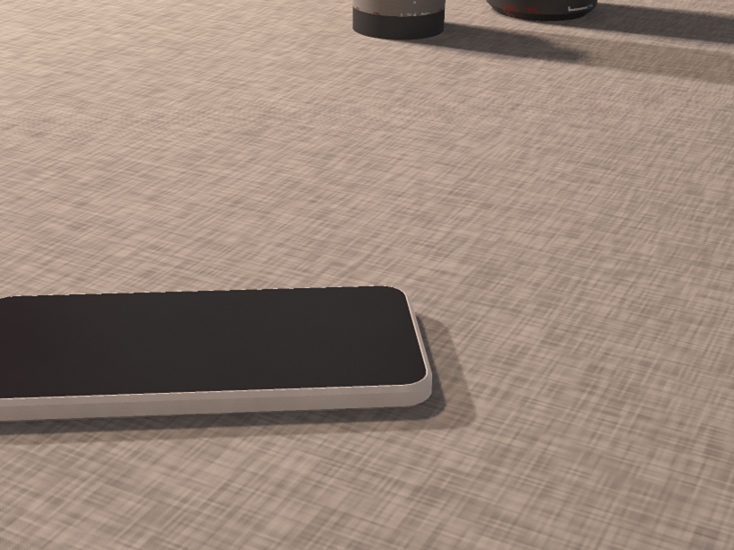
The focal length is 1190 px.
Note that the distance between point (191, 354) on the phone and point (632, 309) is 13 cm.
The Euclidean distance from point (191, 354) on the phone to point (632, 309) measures 13 cm.
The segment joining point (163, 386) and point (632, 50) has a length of 38.8 cm.
